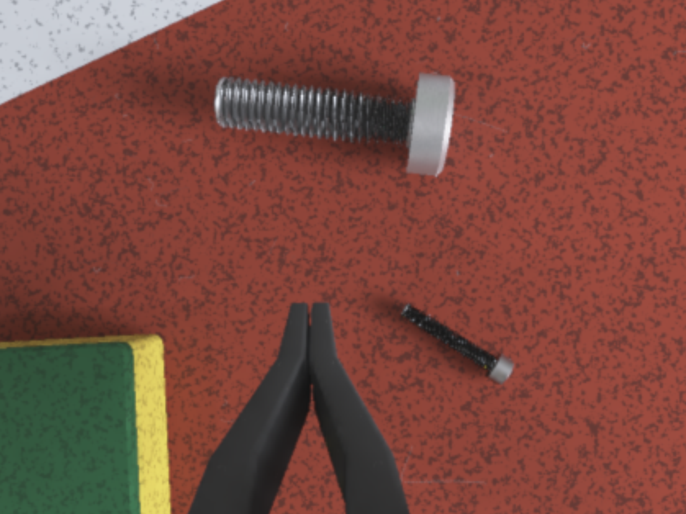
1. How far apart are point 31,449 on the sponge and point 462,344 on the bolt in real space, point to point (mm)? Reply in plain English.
Estimated: 132 millimeters.
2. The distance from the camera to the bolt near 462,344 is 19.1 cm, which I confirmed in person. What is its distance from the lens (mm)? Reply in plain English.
You said it's 191 millimeters.
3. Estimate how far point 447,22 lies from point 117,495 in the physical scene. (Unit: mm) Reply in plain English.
I get 181 millimeters.
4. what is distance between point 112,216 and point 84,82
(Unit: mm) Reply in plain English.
48 millimeters
